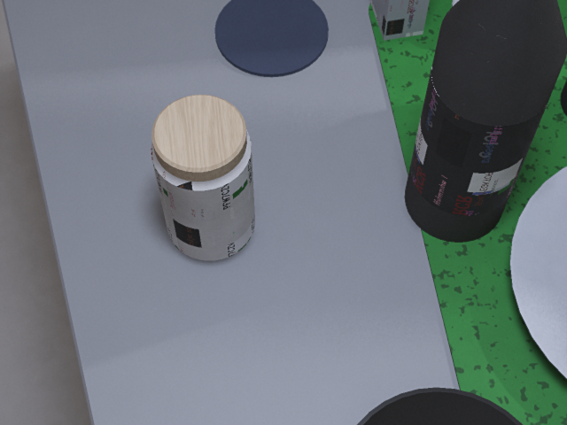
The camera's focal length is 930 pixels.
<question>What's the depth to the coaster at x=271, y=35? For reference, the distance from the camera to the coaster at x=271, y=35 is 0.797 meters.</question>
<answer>0.797 meters</answer>
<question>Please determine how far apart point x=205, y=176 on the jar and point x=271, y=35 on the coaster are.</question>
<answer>0.245 meters</answer>
